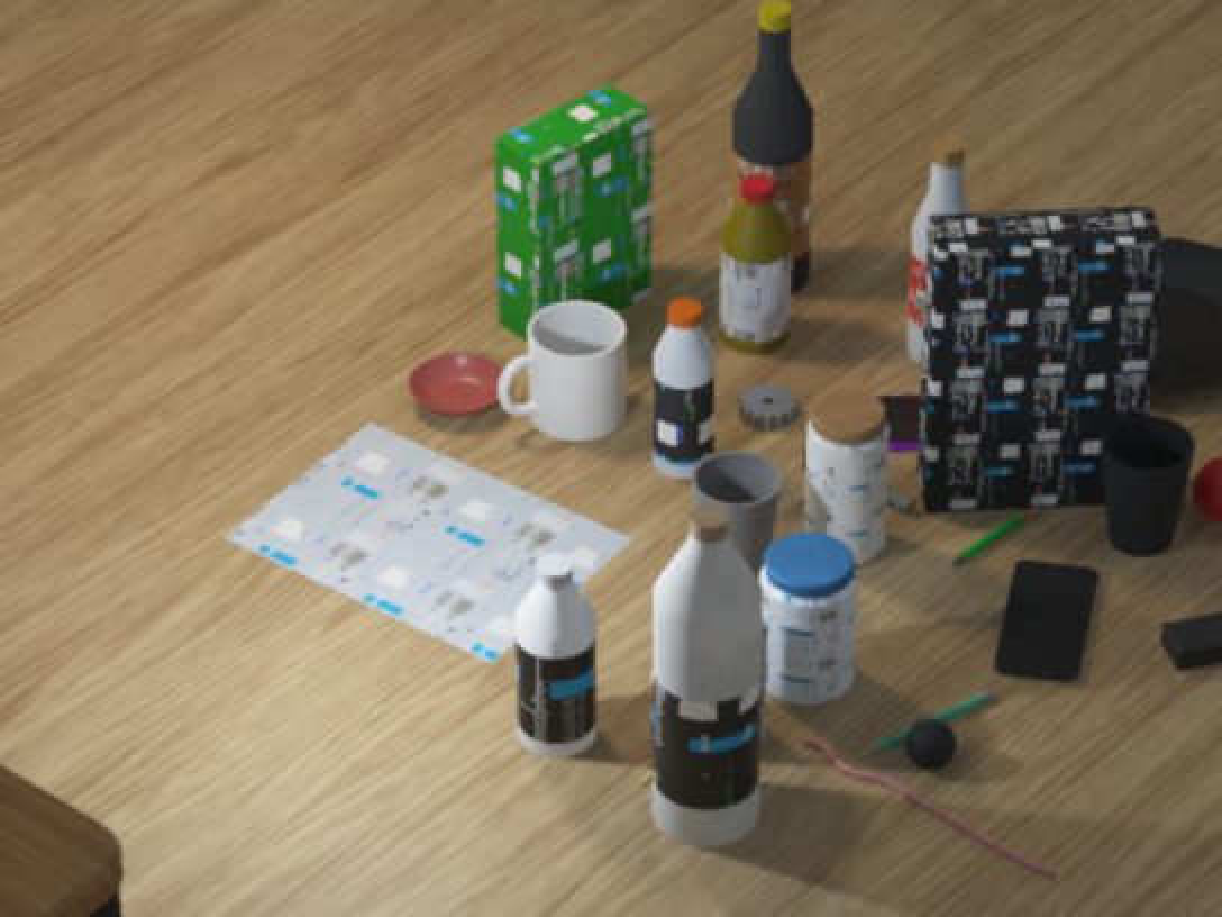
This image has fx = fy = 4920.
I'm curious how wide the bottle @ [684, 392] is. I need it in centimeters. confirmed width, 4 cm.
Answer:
4
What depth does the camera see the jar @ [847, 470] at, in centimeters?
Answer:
328
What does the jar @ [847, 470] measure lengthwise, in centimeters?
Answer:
10
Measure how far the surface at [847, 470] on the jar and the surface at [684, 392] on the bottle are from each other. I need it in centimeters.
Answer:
15
